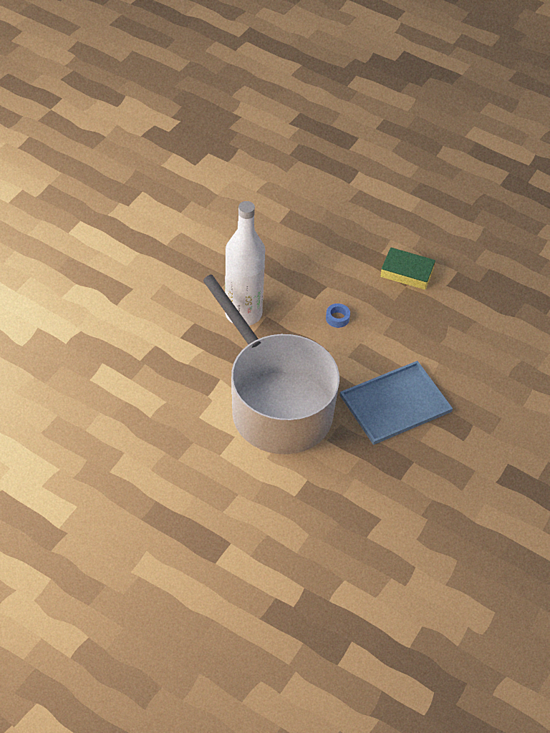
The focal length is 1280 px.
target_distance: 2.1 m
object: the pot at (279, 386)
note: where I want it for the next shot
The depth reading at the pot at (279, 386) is 2.49 m.
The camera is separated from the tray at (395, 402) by 2.48 m.
